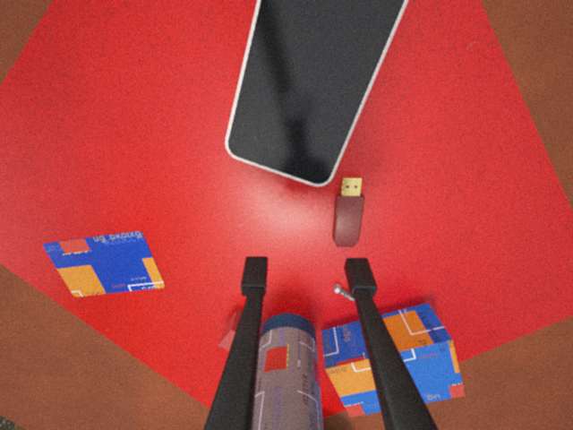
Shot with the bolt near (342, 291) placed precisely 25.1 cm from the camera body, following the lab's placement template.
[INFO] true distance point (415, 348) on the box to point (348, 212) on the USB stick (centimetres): 13.8
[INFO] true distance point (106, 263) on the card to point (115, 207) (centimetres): 6.9
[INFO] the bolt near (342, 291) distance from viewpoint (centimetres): 25.1
